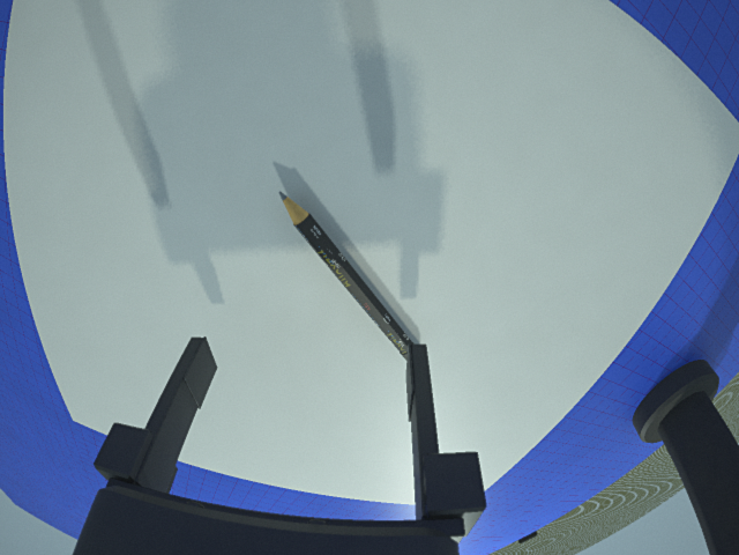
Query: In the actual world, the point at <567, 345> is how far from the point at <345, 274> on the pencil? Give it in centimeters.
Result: About 14 cm.
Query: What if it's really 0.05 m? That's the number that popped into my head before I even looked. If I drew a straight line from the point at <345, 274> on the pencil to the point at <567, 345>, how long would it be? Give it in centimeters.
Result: About 14 cm.
